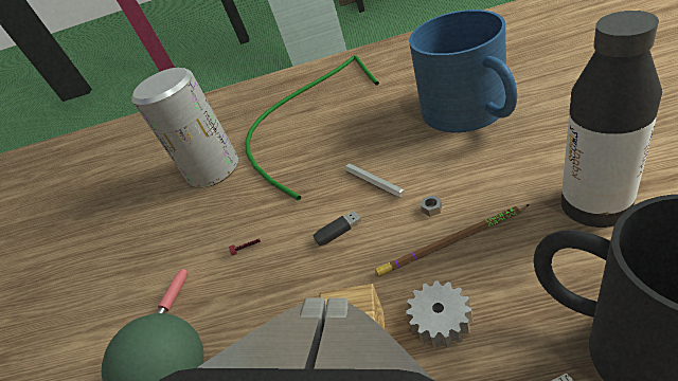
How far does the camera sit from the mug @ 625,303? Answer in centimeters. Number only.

20.2

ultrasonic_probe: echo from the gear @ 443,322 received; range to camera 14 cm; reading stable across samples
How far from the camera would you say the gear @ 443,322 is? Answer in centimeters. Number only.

14

